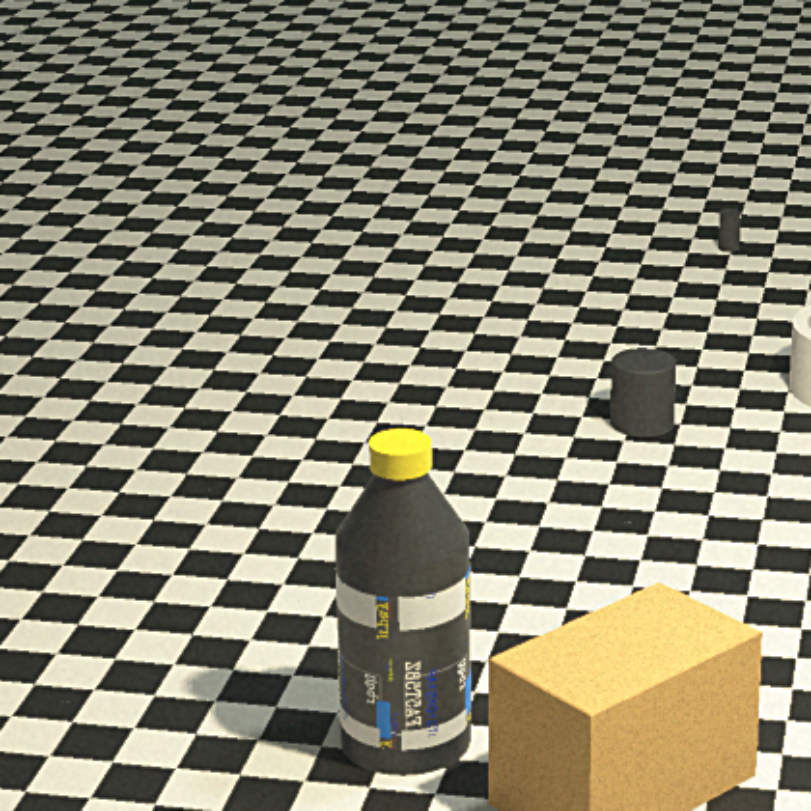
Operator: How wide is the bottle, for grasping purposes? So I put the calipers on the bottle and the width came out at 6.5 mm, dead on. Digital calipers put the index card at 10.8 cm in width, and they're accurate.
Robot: I think there's been a mix-up: it looks like 6.5 cm, not 6.5 mm.
